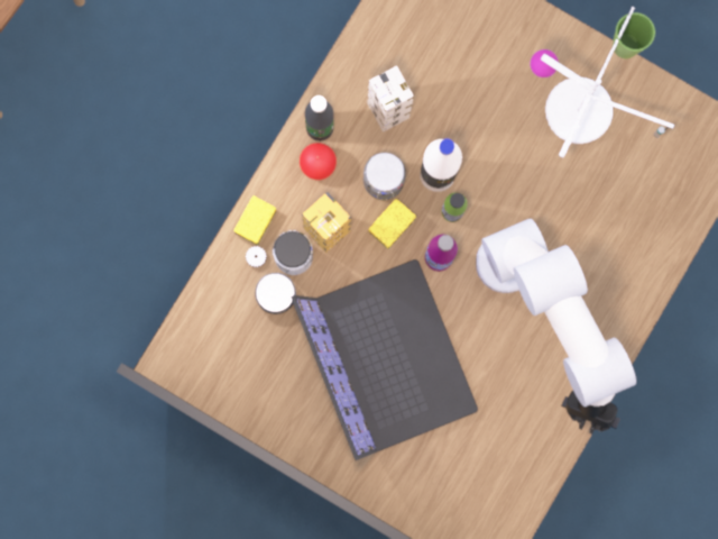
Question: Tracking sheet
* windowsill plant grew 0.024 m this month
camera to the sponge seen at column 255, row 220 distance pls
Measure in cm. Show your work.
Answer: Actual size ≈ 8.7 cm
Endpoints: (245, 238), (265, 202)
Size in pixels = √((265 − 245)² + (238 − 202)²) = 41 px
Focal length ≈ 1610 px
Distance from the camera = focal length × actual size / size in pixels = 1610 × 8.7 / 41 = 341.6 cm
